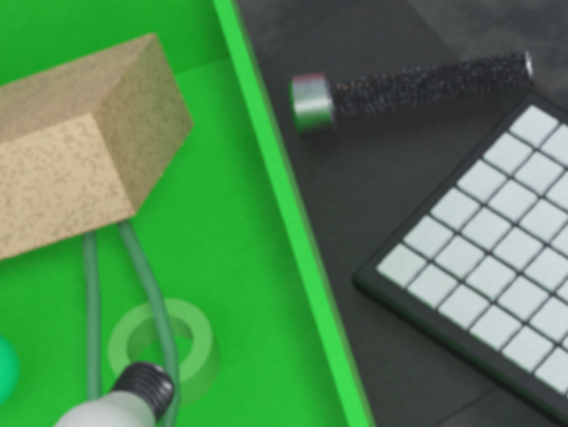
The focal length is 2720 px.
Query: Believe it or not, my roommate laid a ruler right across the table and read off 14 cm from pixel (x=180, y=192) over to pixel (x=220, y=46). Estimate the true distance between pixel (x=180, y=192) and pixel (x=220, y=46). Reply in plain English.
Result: Taking depth into account, pixel (x=180, y=192) and pixel (x=220, y=46) are 14 cm apart.
